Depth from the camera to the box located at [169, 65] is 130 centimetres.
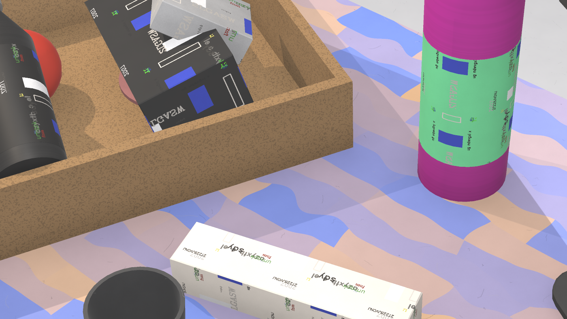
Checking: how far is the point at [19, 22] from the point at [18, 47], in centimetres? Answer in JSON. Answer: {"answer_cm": 24}
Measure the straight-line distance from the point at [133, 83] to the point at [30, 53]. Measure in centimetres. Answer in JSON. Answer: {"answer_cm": 11.4}
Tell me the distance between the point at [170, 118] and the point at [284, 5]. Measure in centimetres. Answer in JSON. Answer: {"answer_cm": 19.8}
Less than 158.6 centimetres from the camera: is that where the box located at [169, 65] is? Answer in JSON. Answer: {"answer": true}
